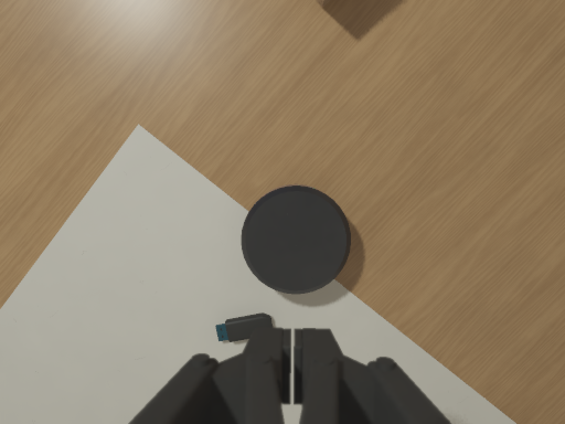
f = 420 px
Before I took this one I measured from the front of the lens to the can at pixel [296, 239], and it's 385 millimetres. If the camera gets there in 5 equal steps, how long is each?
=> 77 millimetres
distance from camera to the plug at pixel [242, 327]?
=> 427 millimetres
